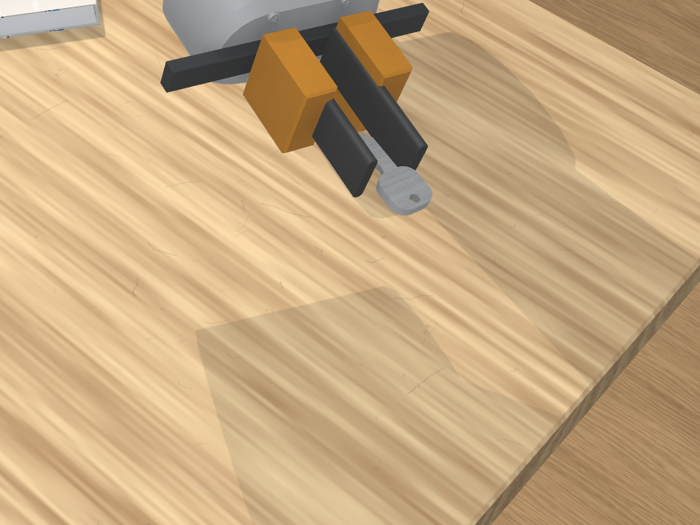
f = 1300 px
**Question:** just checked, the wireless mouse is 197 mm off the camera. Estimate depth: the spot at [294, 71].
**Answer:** 478 mm

